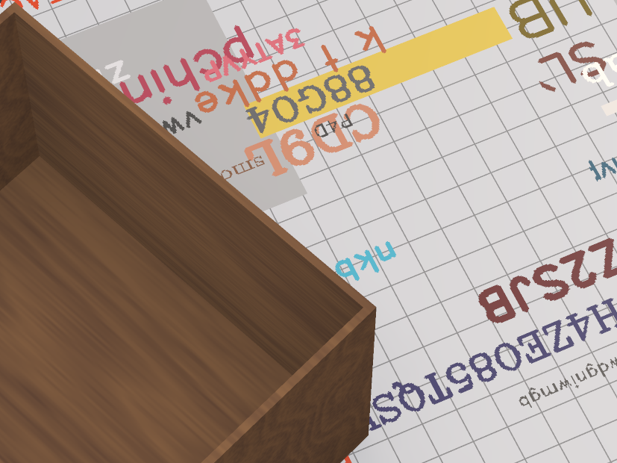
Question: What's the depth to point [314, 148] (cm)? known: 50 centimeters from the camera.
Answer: 50 centimeters

